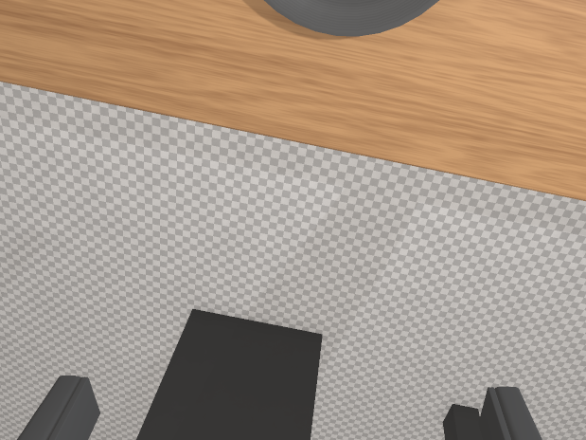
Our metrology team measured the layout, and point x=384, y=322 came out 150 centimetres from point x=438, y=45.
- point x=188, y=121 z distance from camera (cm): 141.2
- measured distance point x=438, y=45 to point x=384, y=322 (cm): 150
